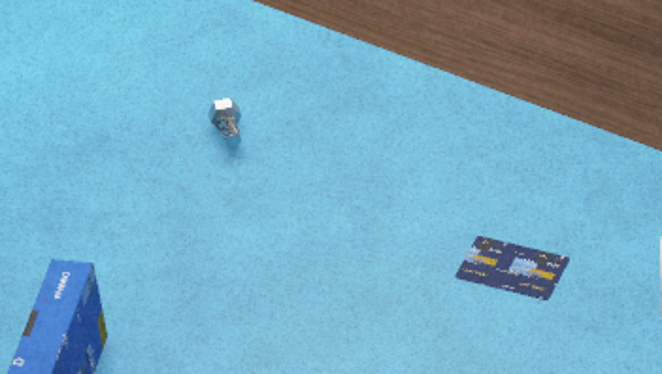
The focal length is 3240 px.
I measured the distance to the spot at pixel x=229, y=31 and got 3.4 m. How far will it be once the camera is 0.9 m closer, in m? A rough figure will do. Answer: That would be 2.5 m.
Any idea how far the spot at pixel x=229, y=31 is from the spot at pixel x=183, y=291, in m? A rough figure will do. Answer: Straight line: 0.4 m.
